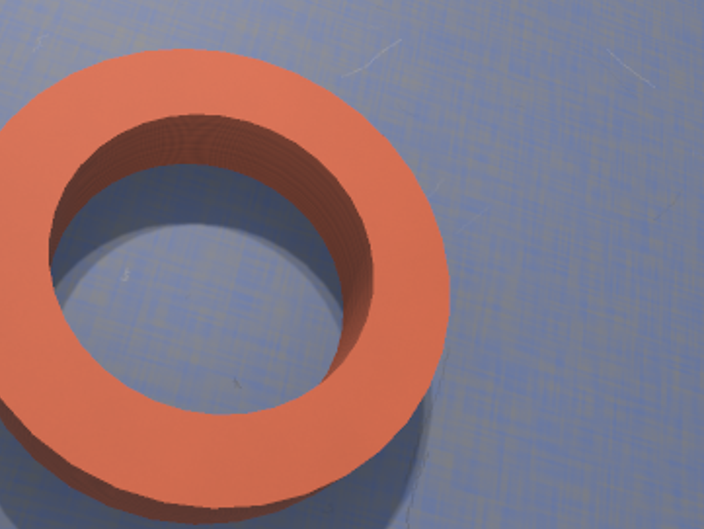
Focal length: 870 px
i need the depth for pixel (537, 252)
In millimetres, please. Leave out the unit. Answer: 259
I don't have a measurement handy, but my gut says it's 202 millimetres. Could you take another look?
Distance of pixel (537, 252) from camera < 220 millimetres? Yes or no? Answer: No
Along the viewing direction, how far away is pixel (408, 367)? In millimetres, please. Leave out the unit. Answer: 203
